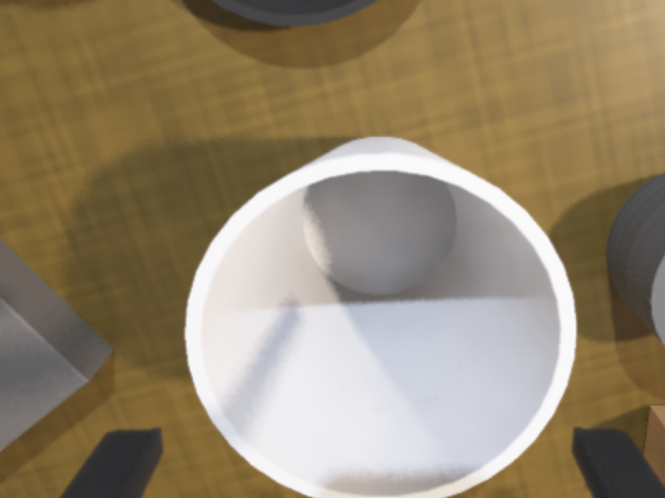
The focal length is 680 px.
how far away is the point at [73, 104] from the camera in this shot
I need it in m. 0.22 m
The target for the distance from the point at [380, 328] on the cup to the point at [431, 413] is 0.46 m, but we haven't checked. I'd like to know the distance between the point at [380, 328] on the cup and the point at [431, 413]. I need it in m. 0.04 m
